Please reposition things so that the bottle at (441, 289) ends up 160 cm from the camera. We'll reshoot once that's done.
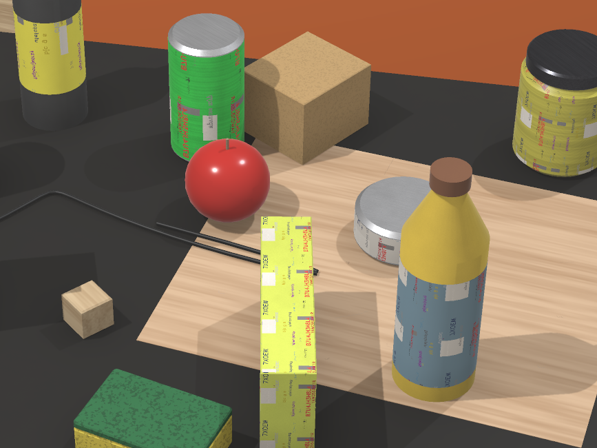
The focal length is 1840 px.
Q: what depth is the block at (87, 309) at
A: Relative to the camera, the block at (87, 309) sits at a depth of 144 cm.
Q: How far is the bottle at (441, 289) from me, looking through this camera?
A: The camera is separated from the bottle at (441, 289) by 134 cm.
